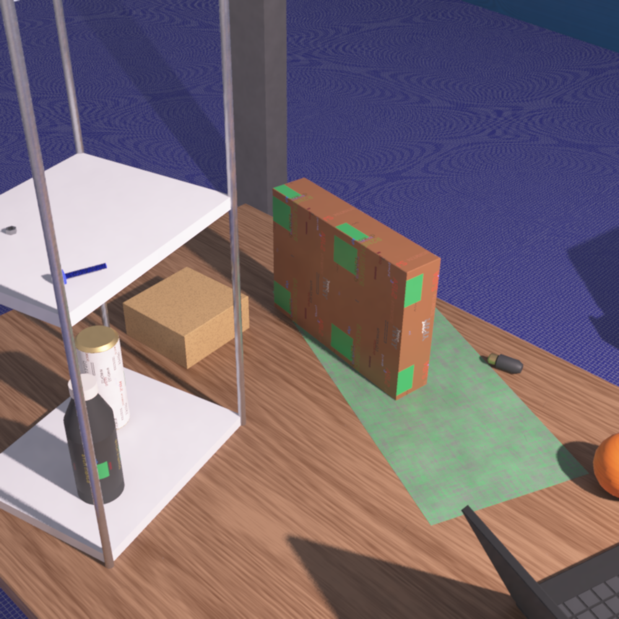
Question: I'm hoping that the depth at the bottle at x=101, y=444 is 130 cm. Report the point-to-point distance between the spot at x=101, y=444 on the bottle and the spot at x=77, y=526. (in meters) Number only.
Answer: 0.103

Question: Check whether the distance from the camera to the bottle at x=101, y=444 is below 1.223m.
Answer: Yes

